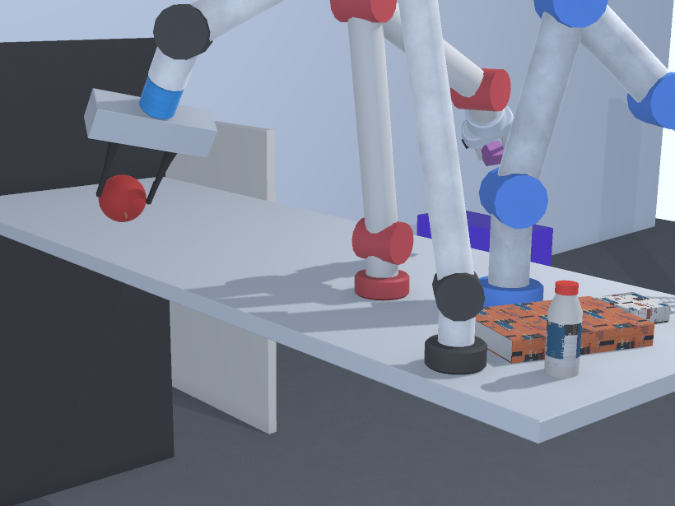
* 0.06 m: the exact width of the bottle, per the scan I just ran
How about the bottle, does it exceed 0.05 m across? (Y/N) Y
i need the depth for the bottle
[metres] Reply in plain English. The bottle has a depth from the camera of 1.96 m.
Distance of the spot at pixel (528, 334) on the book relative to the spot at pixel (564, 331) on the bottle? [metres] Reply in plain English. Straight-line distance, the spot at pixel (564, 331) on the bottle to the spot at pixel (528, 334) on the book: 0.13 m.
